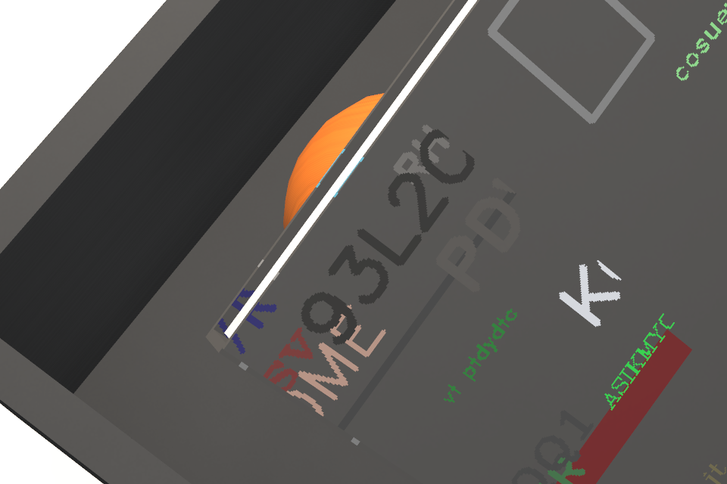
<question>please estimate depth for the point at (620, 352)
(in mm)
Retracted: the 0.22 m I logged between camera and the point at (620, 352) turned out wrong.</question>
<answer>253</answer>
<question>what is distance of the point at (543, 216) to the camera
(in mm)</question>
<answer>241</answer>
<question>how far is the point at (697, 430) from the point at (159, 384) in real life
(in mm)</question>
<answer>214</answer>
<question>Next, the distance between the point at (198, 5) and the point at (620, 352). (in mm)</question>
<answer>151</answer>
